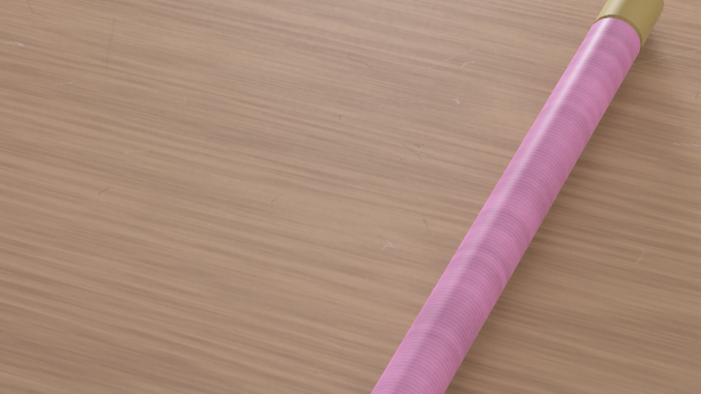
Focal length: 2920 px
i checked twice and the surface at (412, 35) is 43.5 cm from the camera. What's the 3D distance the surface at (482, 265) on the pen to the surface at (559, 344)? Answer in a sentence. The segment joining the surface at (482, 265) on the pen and the surface at (559, 344) has a length of 1.4 cm.
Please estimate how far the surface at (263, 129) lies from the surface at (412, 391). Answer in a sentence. A string stretched from the surface at (263, 129) to the surface at (412, 391) would measure 7.3 cm.
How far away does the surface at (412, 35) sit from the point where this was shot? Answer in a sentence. The camera depth at the surface at (412, 35) is 43.5 cm.
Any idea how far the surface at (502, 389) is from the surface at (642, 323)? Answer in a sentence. Going straight from the surface at (502, 389) to the surface at (642, 323) covers 2.2 cm.
